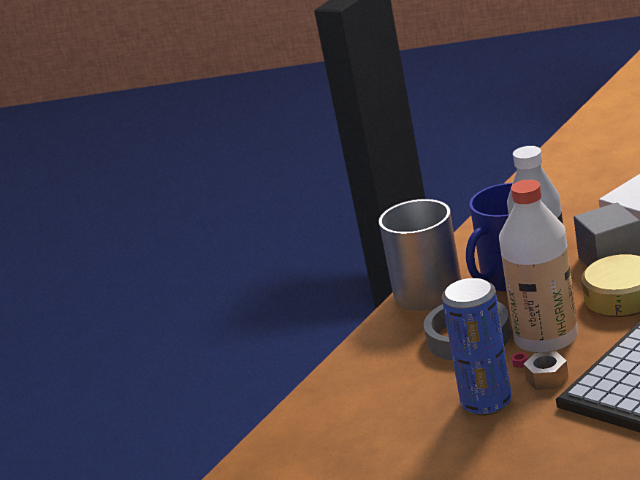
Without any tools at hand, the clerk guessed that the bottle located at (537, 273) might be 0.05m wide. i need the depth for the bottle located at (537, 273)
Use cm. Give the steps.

Real span ≈ 6.8 cm
Edges: (503, 270), (568, 261)
Span in pixels = √((568 - 503)² + (270 - 261)²) = 66 px
Focal length ≈ 1460 px
Distance = focal length · real span / span in pixels = 1460 · 6.8 / 66 = 150.4 cm
